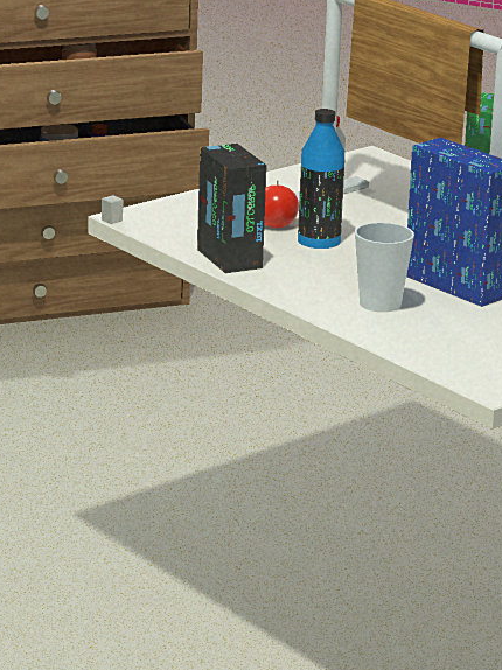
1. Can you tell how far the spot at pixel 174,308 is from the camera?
It's about 17.6 feet away.
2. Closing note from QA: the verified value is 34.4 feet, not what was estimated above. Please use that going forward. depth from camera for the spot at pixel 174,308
According to the information above, 34.4 feet.
